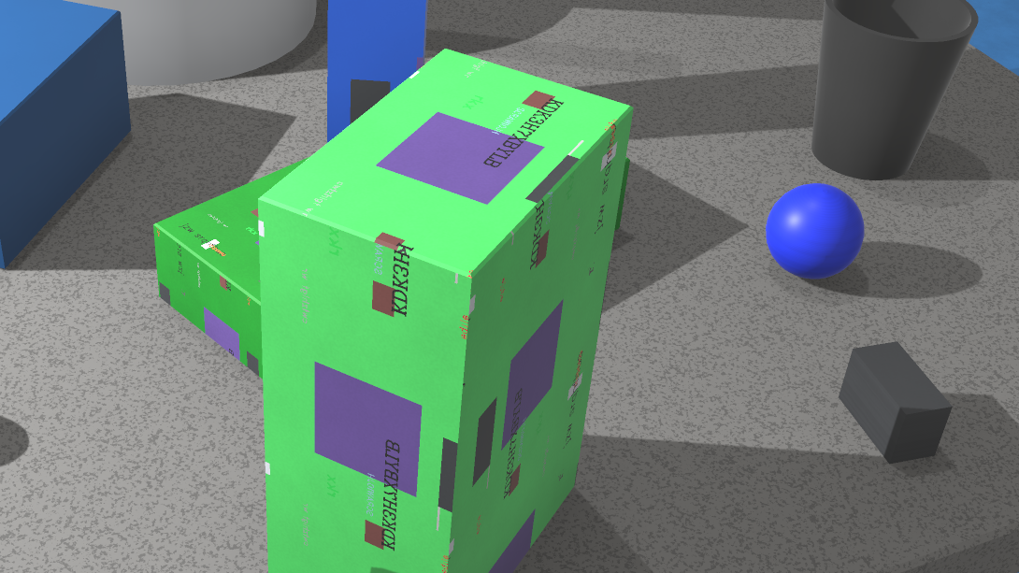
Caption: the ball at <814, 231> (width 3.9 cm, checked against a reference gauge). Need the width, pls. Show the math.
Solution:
Actual span = 3.9 cm (from the question)
No estimate is needed, so the answer is 3.9 cm.
